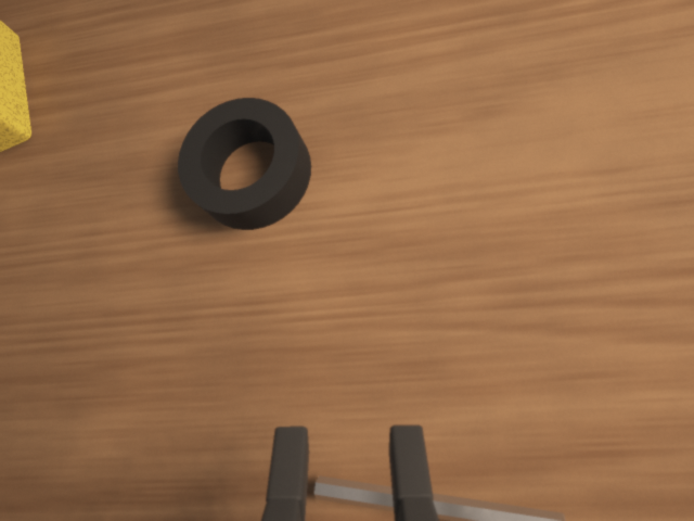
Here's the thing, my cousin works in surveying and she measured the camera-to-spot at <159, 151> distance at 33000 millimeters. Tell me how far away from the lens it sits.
That 33000 millimeters doesn't fit this picture. I'd estimate 245 millimeters.
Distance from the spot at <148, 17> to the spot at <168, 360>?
Roughly 178 millimeters in a straight line.
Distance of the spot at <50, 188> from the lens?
The camera is 252 millimeters from the spot at <50, 188>.
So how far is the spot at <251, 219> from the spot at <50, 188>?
Somewhere around 112 millimeters.
